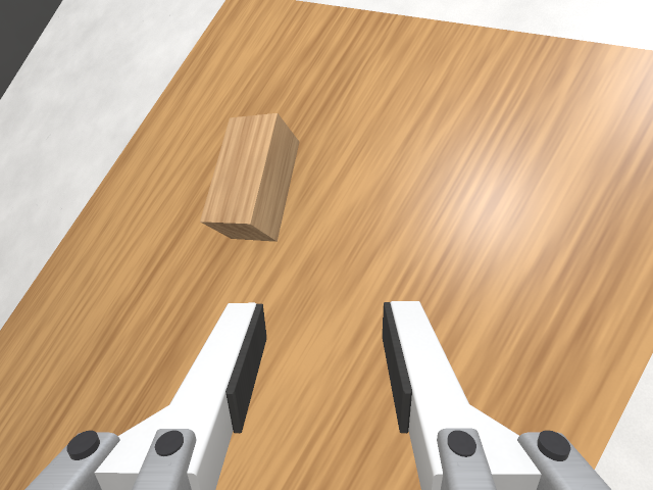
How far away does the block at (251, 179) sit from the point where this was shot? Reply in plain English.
Looks like 0.223 meters.
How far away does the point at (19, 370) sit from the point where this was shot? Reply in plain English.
The point at (19, 370) sits about 0.295 meters away.
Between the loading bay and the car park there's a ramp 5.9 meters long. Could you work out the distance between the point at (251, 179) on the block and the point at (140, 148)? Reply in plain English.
My estimate is 0.169 meters.
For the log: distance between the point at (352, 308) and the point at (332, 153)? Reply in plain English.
approx 0.108 meters
